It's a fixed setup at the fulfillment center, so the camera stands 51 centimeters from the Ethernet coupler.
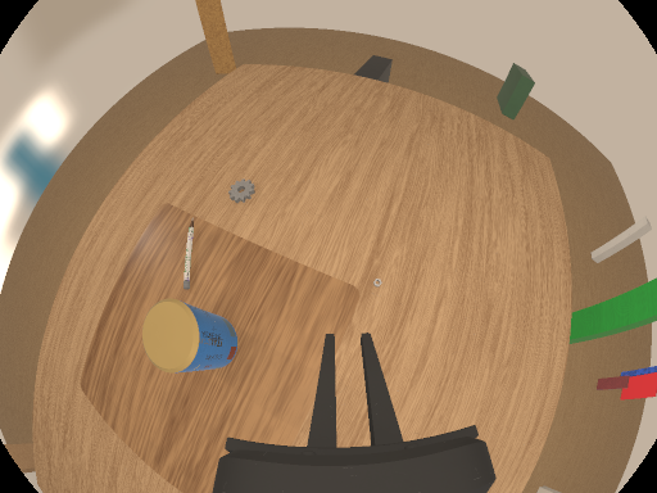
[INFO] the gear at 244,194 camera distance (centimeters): 36
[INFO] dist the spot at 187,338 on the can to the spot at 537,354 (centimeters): 49
